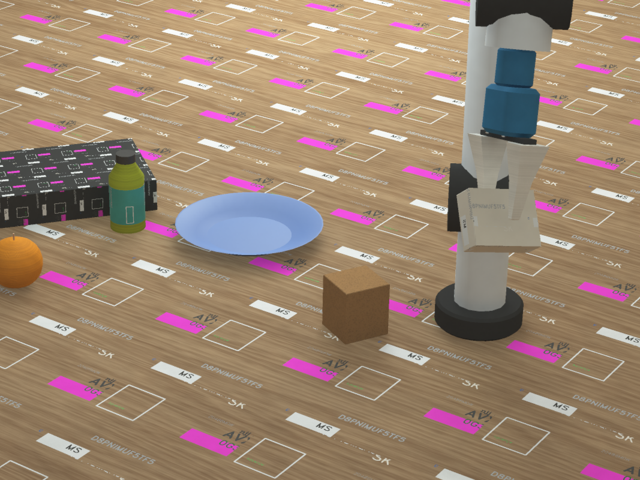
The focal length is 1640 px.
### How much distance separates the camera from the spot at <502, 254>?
2.24 meters.

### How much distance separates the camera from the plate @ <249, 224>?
2.58 meters.

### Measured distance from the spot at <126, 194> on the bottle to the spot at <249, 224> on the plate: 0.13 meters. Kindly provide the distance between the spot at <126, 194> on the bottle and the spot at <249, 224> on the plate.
0.13 meters.

